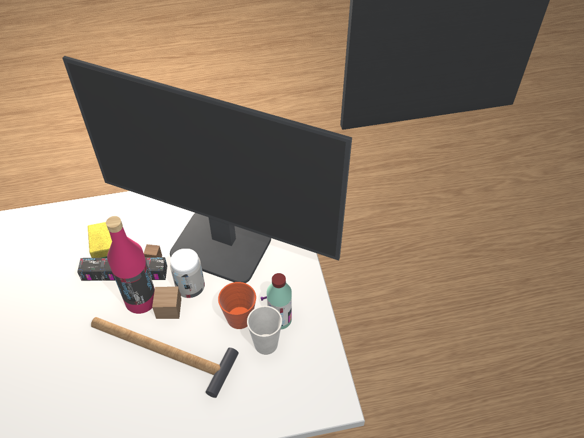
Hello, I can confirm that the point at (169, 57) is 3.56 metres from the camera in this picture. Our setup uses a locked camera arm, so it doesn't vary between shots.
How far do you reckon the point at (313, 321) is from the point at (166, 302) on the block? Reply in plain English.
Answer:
Straight-line distance, the point at (166, 302) on the block to the point at (313, 321): 0.39 metres.
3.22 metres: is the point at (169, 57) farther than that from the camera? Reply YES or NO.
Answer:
YES.
